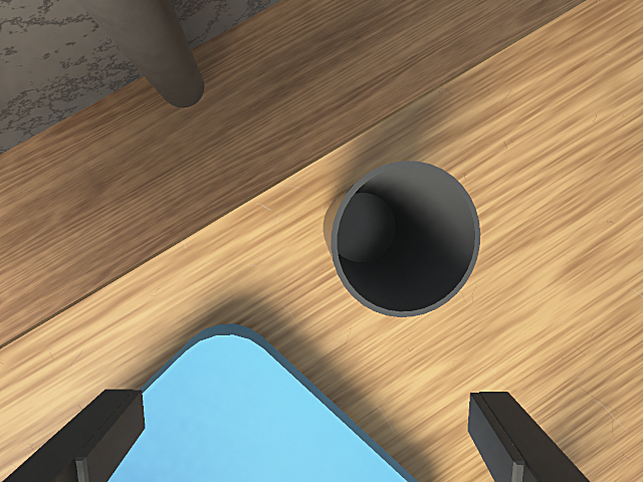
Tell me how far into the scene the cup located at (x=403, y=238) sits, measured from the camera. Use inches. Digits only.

11

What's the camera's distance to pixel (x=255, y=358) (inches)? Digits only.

11.2

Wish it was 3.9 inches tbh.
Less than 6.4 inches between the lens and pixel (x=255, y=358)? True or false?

false

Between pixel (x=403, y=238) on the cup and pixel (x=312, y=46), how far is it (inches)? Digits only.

28

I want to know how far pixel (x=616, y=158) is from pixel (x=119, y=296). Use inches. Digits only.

15.2

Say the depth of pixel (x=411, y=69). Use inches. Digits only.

35.2

